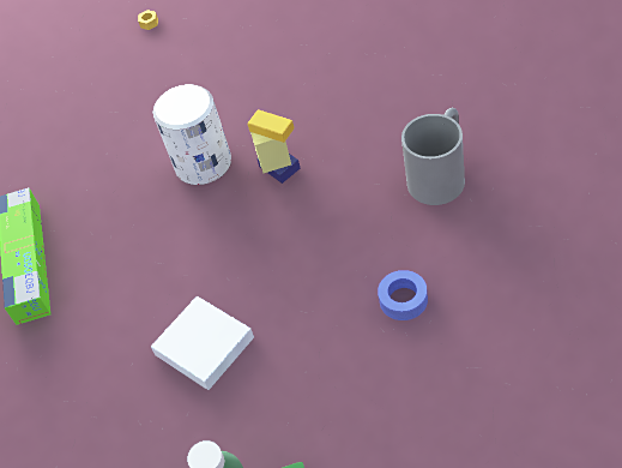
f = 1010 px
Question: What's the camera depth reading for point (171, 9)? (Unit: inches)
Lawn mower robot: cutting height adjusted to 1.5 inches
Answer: 58.6 inches

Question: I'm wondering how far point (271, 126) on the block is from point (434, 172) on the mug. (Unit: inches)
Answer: 7.9 inches

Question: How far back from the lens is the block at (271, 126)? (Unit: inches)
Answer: 46.9 inches

